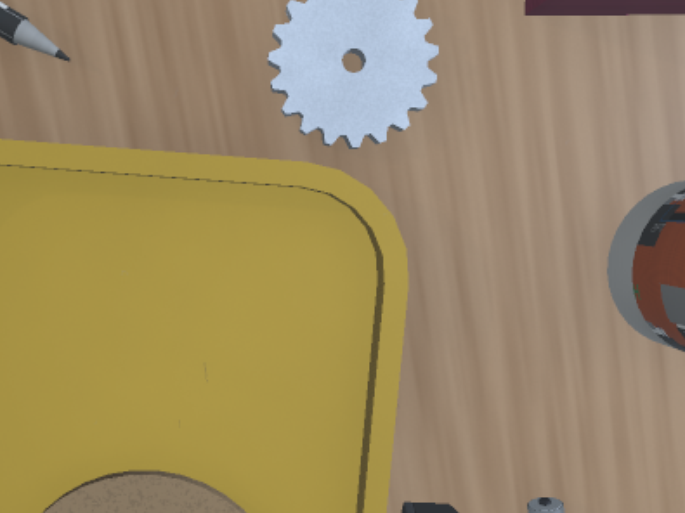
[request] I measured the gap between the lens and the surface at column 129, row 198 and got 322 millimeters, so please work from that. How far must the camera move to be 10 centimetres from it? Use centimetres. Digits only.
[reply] 22.2
